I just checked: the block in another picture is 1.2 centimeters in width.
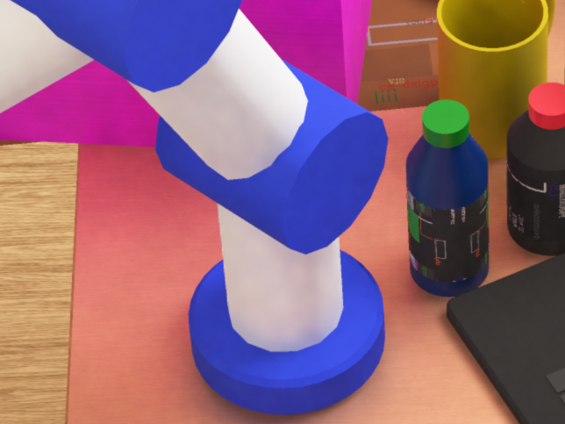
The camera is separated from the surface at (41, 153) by 318 centimeters.
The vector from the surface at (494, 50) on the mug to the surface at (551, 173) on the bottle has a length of 10 centimeters.
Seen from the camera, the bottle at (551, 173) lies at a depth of 208 centimeters.
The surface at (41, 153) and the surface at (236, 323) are 115 centimeters apart.
